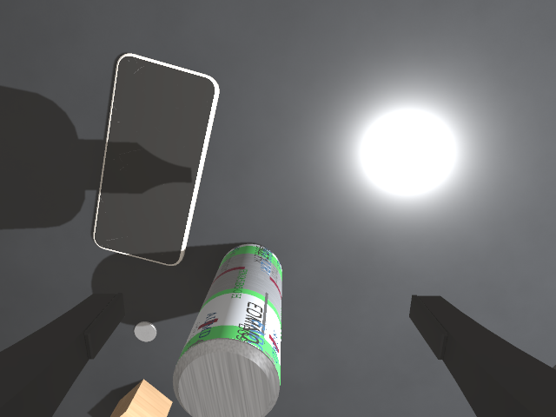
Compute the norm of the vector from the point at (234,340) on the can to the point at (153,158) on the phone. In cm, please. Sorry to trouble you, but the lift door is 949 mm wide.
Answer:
~16.1cm
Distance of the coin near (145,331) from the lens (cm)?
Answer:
~30.9cm
